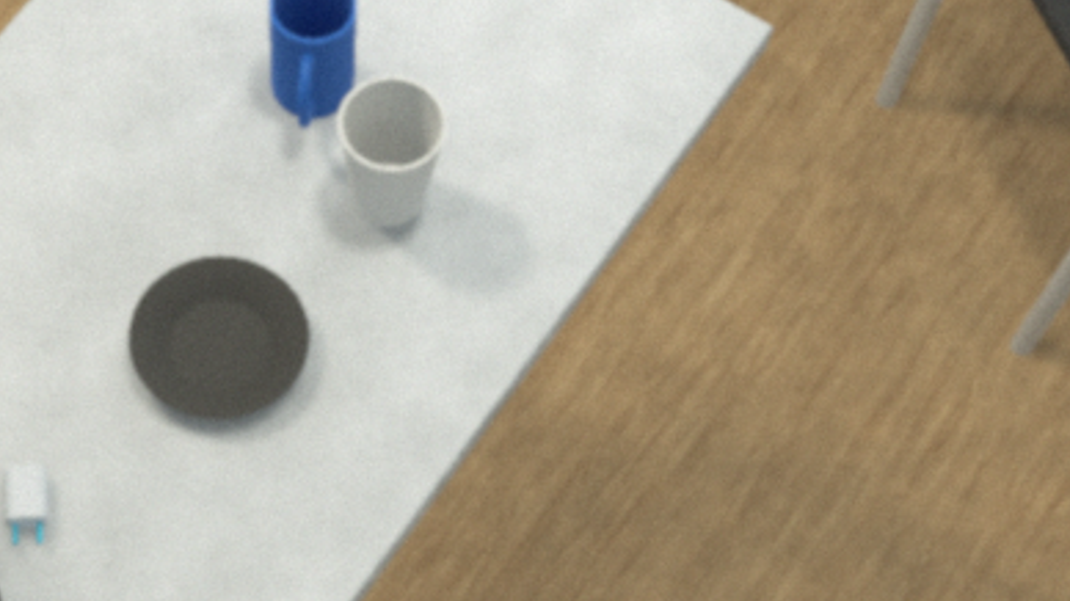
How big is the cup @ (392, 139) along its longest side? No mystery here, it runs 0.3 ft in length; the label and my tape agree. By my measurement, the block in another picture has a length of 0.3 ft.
0.3 ft.
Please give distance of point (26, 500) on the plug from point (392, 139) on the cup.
Approx. 1.1 ft.
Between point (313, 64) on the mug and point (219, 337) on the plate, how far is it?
Approx. 0.6 ft.
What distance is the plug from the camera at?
Approx. 4.4 ft.
